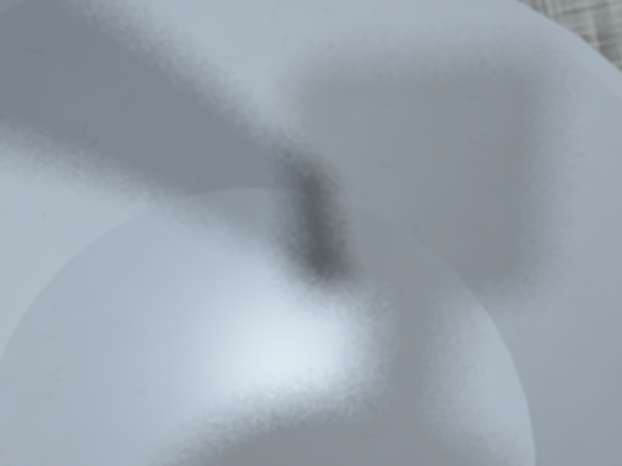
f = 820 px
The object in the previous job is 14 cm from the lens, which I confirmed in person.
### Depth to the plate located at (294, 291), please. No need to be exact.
Approx. 13 cm

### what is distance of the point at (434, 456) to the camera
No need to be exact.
Approx. 13 cm

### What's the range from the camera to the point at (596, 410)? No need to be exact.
Approx. 13 cm

